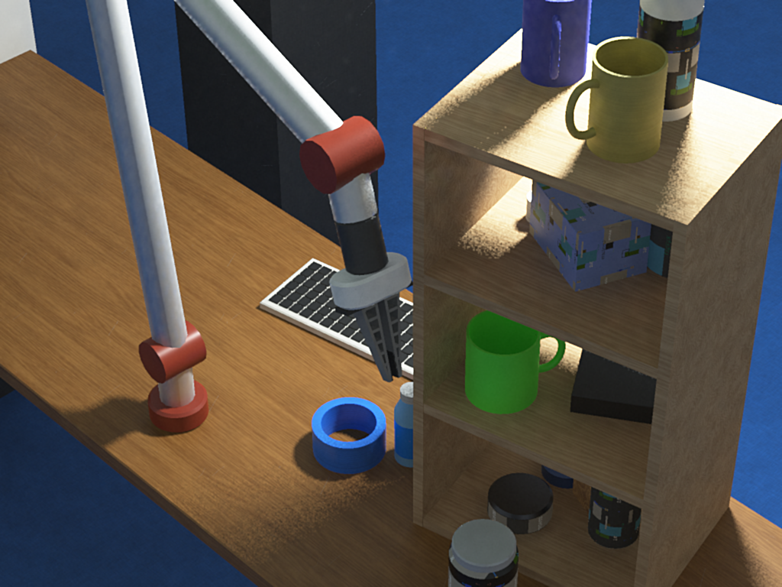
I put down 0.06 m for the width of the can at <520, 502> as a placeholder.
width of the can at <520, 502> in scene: 0.08 m
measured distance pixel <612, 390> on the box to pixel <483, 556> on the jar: 0.26 m
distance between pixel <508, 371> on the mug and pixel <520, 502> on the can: 0.24 m
